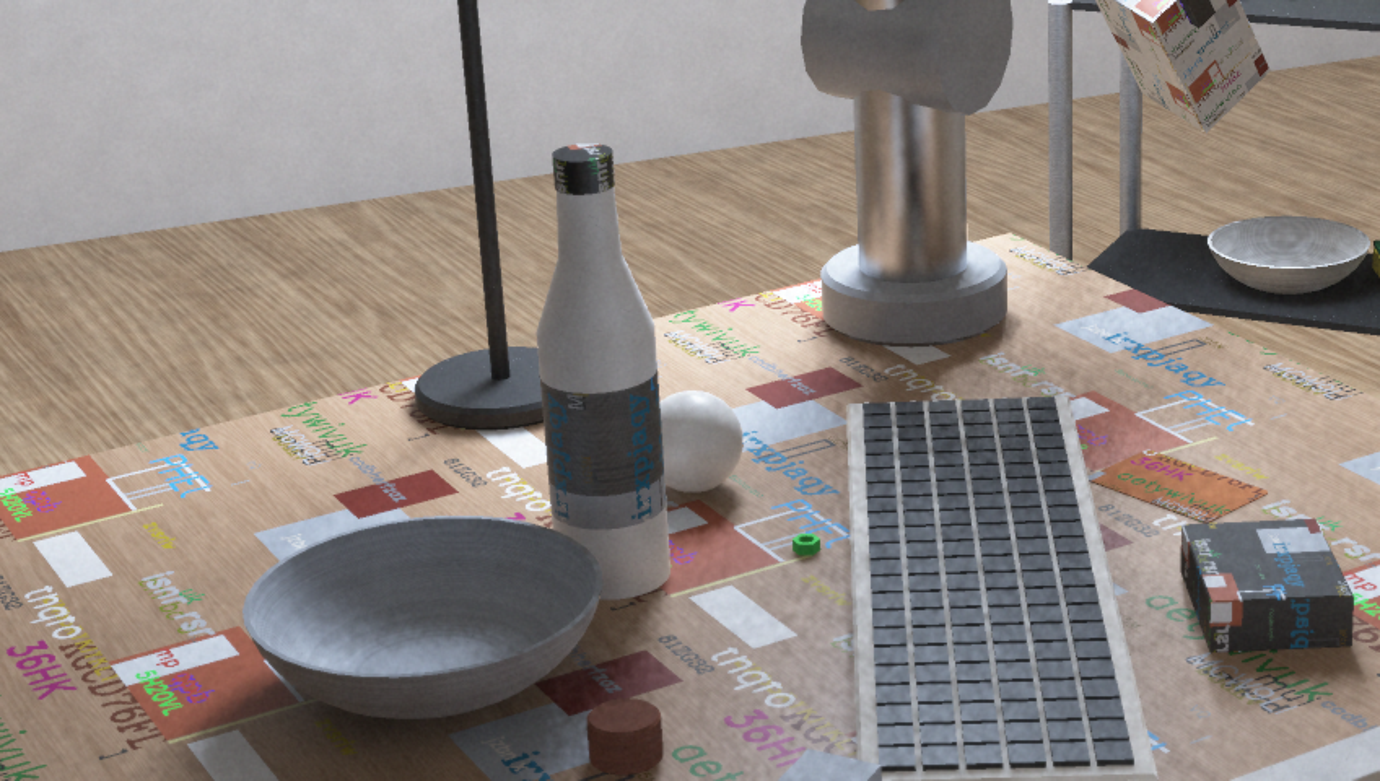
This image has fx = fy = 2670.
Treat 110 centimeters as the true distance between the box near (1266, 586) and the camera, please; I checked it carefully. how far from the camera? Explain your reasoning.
Depth = 110.0 cm (given)
There's nothing to calculate: the depth is 110.0 cm.
